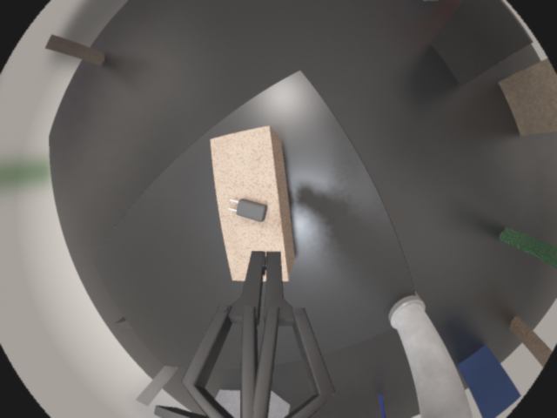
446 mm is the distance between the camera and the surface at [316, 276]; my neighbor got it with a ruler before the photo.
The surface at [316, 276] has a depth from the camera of 446 mm.
